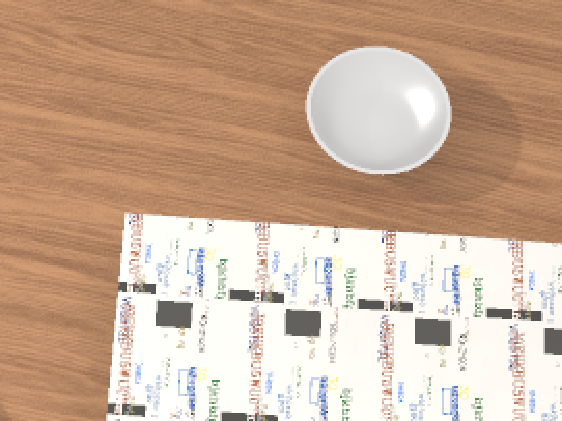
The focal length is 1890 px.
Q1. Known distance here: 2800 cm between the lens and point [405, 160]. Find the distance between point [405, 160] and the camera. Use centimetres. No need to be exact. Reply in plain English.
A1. That 2800 cm doesn't fit this picture. I'd estimate 124 cm.

